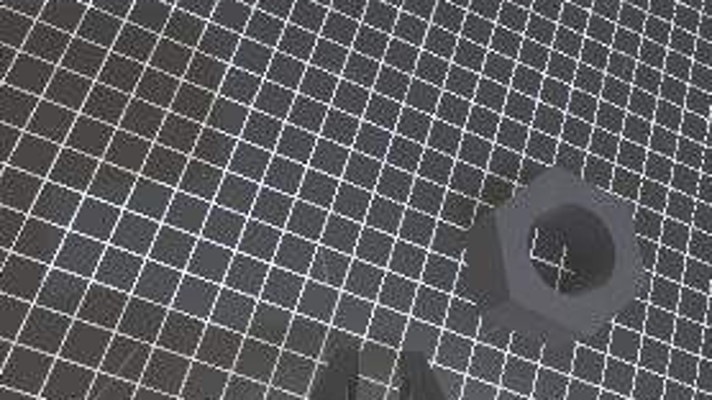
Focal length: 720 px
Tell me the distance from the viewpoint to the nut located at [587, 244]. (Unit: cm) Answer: Approx. 19.2cm.
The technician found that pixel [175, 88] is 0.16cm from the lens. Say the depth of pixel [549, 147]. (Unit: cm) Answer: Approx. 21cm.
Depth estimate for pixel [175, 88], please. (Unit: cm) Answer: I think there's been a mix-up: it looks like 18.8cm, not 0.16cm.
